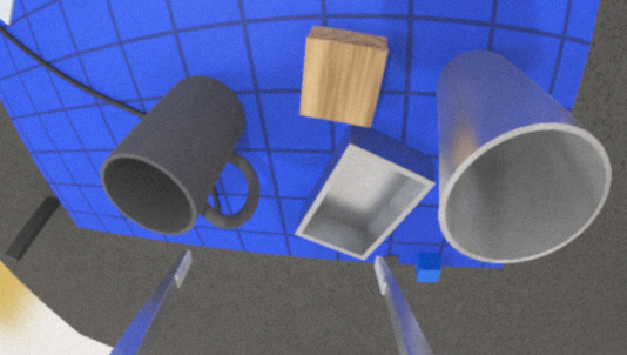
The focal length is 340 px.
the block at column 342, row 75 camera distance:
20 centimeters
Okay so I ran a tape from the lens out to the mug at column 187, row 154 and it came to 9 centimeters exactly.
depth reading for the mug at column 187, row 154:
9 centimeters
